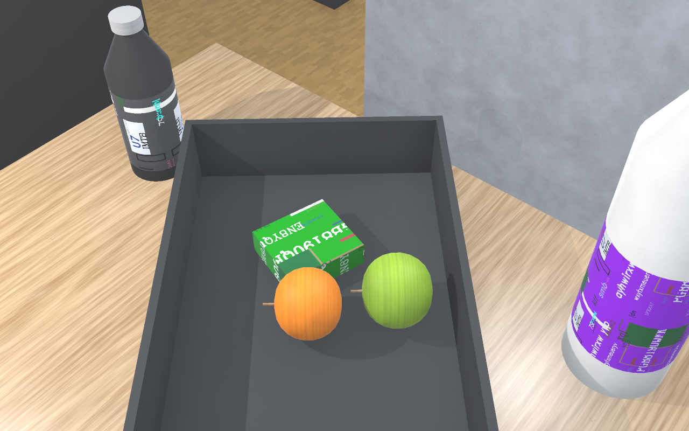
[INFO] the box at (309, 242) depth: 0.69 m.
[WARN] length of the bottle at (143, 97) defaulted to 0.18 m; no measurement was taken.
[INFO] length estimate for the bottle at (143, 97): 0.188 m.
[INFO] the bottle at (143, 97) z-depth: 0.713 m.
